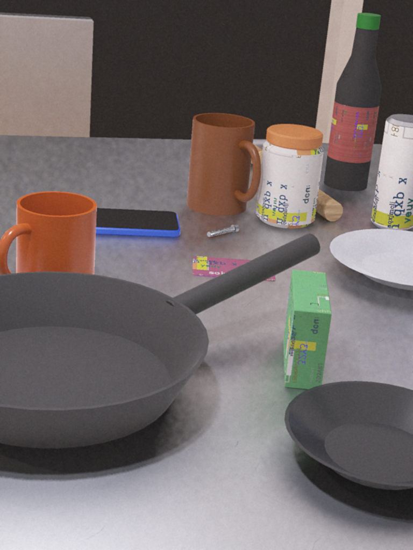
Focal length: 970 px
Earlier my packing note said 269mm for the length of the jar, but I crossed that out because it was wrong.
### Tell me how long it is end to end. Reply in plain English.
124mm or so.

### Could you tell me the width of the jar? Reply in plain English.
My estimate is 68mm.

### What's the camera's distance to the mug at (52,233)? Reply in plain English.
Approximately 881mm.

